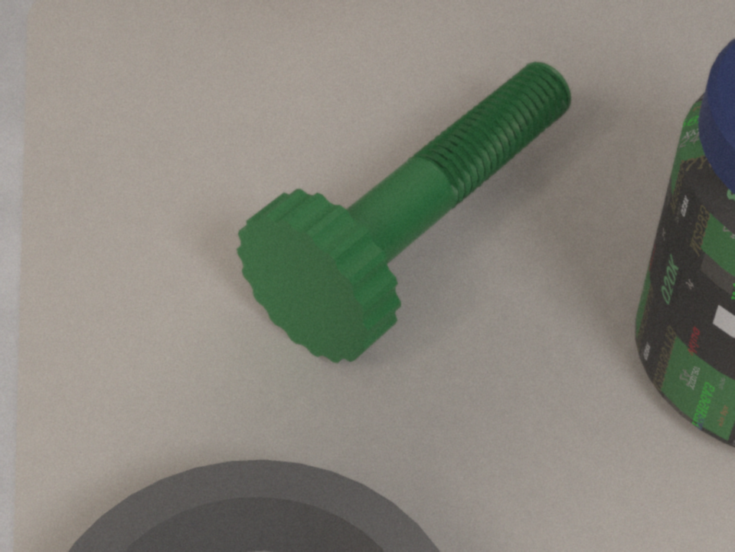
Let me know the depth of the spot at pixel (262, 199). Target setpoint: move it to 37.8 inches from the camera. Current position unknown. 17.6 inches
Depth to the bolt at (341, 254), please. 14.6 inches
